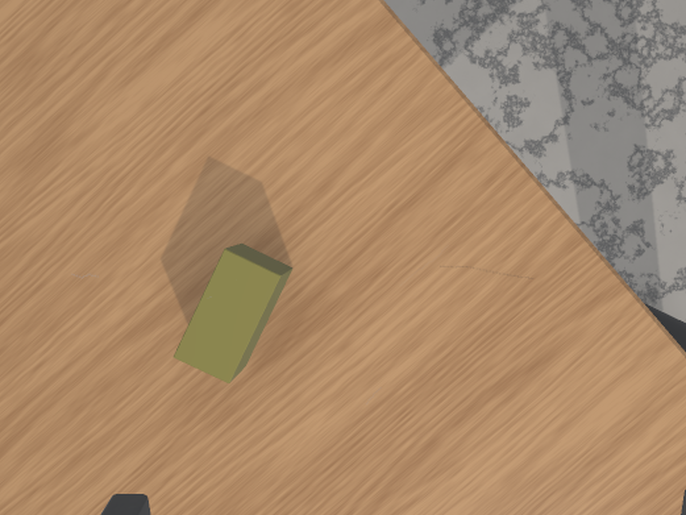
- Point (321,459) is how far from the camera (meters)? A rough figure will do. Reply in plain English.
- Around 0.3 m.
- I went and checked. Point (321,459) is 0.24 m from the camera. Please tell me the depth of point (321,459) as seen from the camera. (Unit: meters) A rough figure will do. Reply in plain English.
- 0.24 m.
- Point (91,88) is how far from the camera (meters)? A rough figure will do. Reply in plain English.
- The camera is 0.24 m from point (91,88).
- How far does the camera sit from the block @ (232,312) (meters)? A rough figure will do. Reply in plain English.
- The camera is 0.22 m from the block @ (232,312).
